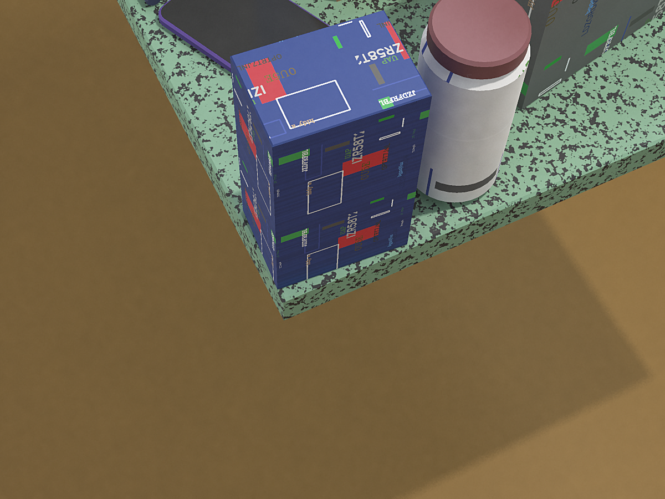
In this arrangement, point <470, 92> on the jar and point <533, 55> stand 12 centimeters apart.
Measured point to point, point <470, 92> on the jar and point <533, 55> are 12 centimeters apart.
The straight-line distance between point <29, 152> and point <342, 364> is 59 centimeters.
